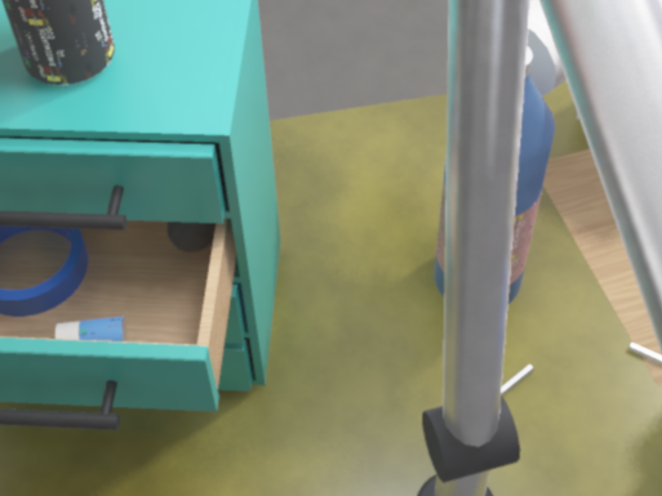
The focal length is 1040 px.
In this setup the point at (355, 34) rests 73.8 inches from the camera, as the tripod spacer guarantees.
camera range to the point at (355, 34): 73.8 inches.
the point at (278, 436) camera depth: 33.1 inches.
